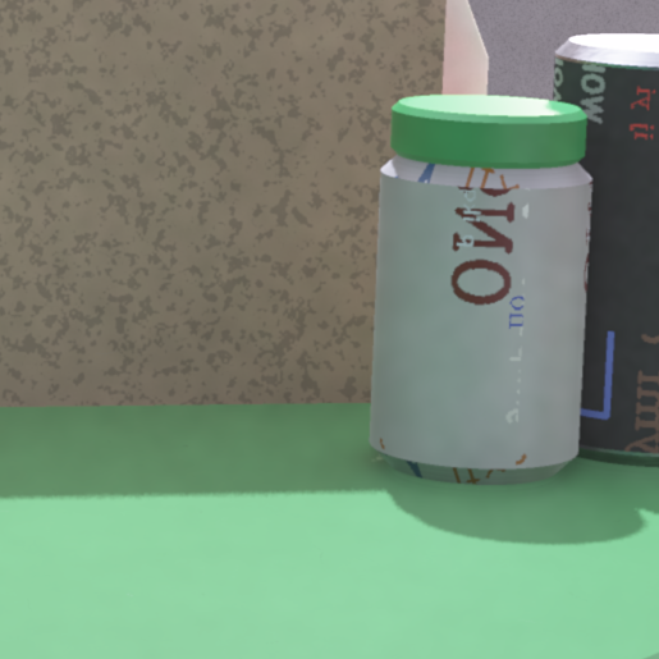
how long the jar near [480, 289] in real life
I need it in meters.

0.11 meters

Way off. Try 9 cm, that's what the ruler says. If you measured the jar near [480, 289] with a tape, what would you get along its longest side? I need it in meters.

0.09 meters

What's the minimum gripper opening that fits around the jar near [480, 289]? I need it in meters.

0.048 meters

